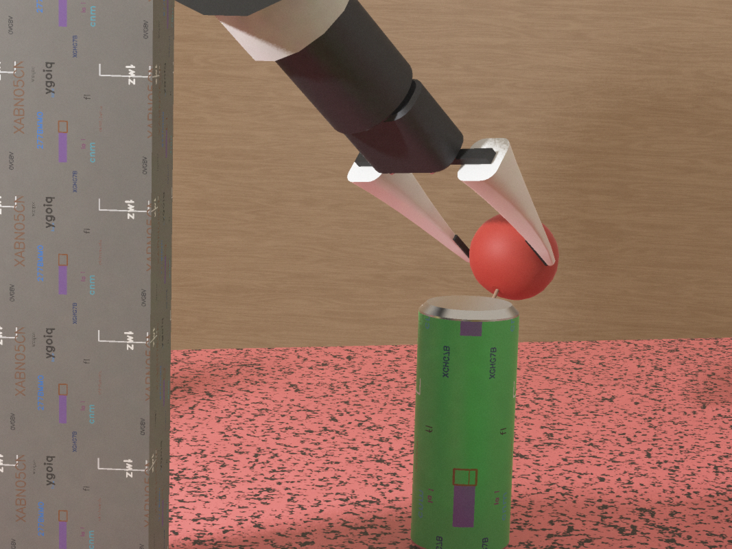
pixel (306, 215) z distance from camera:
333.7 cm
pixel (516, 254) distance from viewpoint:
105.4 cm
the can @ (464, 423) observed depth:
83.8 cm
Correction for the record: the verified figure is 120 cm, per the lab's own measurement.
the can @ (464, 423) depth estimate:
120 cm
